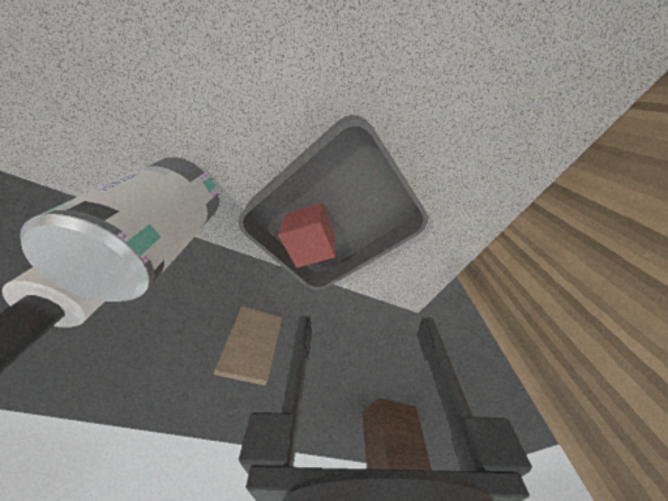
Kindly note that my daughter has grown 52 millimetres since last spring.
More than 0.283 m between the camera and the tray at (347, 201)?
no
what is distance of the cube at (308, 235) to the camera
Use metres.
0.218 m
